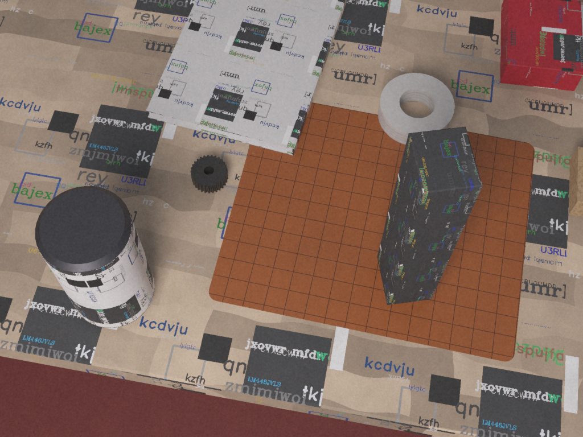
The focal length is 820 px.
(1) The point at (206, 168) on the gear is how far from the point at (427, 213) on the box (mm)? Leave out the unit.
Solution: 253
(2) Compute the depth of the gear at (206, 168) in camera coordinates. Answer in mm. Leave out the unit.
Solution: 710
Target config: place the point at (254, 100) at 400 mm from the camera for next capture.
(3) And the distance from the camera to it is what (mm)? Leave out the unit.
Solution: 738
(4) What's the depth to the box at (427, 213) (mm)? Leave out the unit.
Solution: 518
